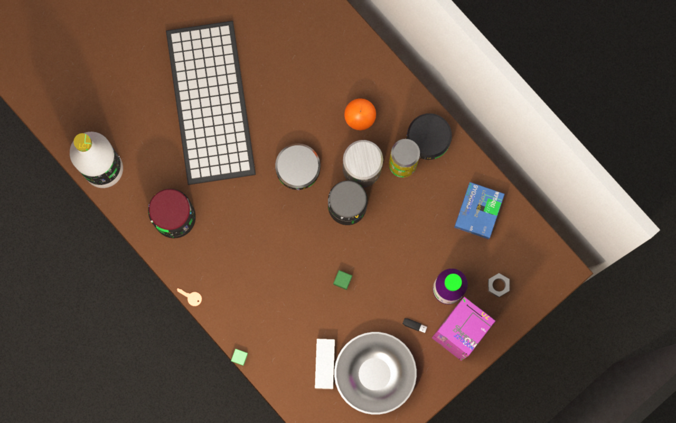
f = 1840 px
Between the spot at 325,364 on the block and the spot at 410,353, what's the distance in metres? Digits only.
0.16
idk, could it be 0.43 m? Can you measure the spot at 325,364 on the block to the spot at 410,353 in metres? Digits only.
0.16
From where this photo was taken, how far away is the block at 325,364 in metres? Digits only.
3.42
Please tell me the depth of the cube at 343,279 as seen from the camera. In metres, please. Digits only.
3.45
